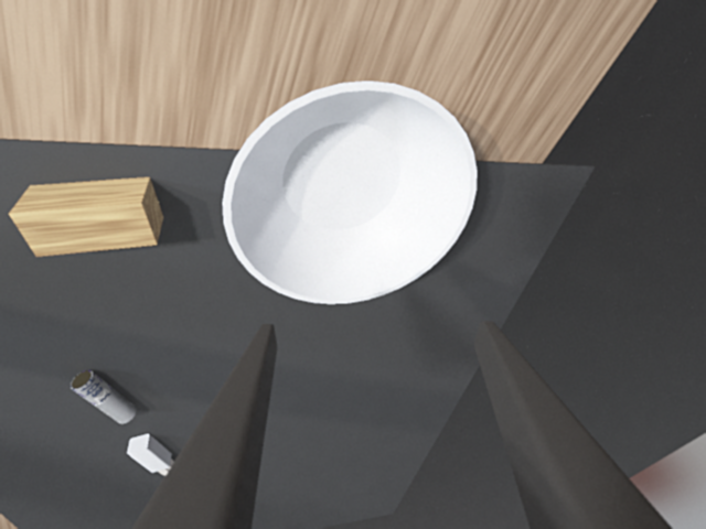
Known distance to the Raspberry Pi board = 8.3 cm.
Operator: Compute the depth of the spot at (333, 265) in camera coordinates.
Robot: 22.4 cm
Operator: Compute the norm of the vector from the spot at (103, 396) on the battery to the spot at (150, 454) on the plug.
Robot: 8.9 cm
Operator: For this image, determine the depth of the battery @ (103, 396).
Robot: 26.4 cm
